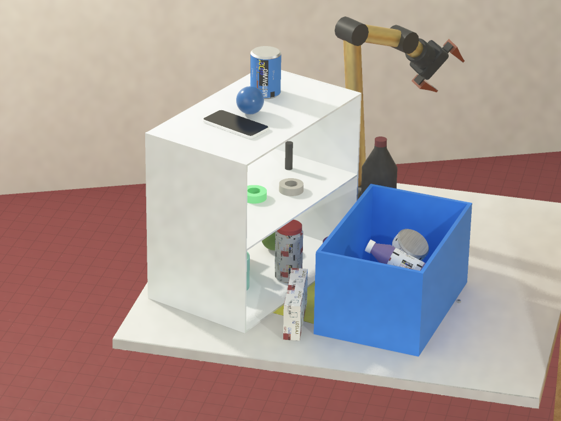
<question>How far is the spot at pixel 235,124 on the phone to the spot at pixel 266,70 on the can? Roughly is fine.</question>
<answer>about 19 centimetres</answer>
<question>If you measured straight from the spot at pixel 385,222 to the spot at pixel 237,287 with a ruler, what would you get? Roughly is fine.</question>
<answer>about 48 centimetres</answer>
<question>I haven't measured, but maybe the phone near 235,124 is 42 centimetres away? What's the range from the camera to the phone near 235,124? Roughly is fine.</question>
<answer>about 491 centimetres</answer>
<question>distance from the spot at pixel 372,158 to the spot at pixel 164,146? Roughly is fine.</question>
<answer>about 59 centimetres</answer>
